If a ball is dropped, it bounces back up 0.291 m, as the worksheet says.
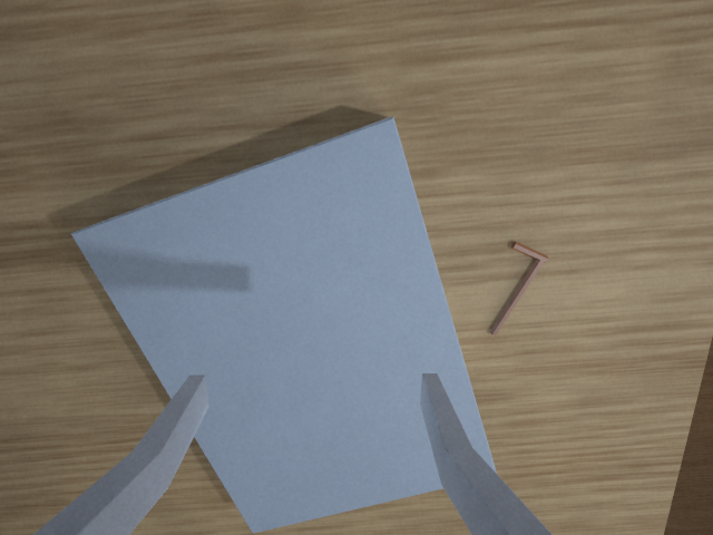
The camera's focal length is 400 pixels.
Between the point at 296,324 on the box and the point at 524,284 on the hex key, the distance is 0.13 m.
